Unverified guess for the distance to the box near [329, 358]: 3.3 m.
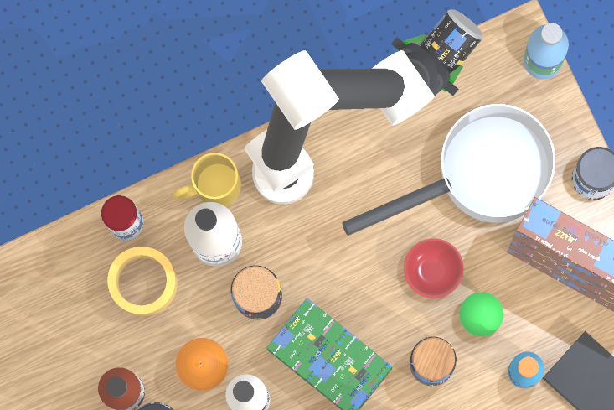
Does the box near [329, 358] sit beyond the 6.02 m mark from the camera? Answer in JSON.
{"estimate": false}
